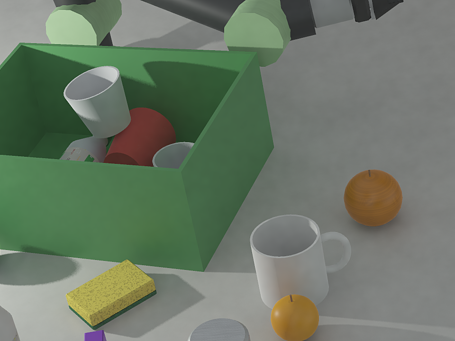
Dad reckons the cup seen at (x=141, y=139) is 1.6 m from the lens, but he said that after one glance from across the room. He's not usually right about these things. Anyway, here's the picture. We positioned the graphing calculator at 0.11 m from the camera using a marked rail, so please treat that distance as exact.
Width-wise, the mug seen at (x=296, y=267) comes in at 0.13 m.
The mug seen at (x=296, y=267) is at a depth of 1.83 m.
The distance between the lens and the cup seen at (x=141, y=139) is 2.14 m.
